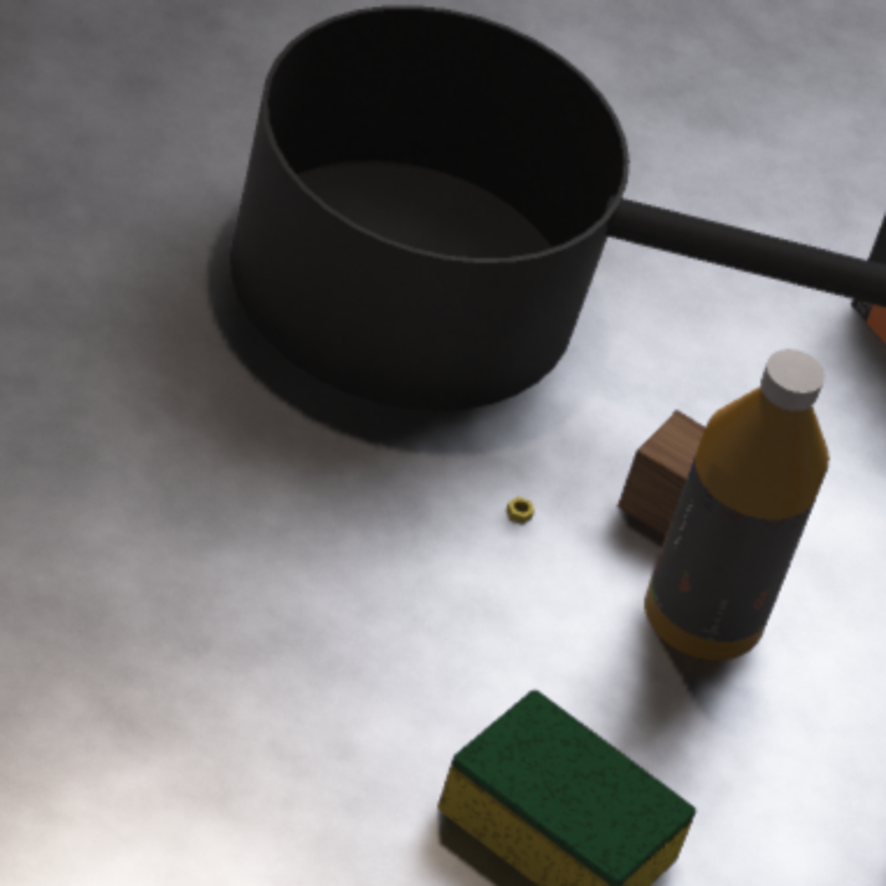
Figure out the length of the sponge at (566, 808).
Around 0.11m, longest side.

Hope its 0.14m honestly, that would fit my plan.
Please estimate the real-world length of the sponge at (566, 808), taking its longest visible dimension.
Estimated 0.11m.

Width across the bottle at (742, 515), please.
Around 0.06m across.

